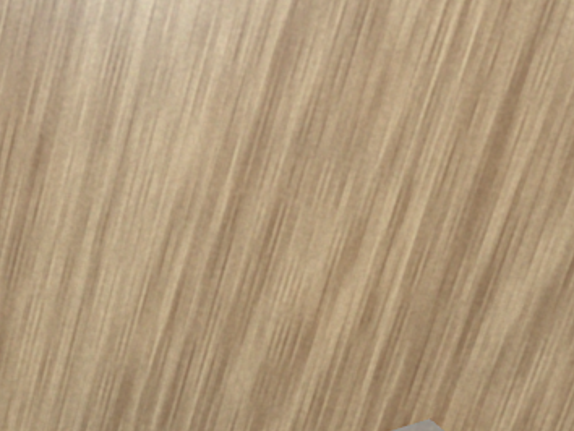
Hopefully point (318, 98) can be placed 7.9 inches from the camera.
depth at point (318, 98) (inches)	7.7
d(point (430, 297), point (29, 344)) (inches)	4.9
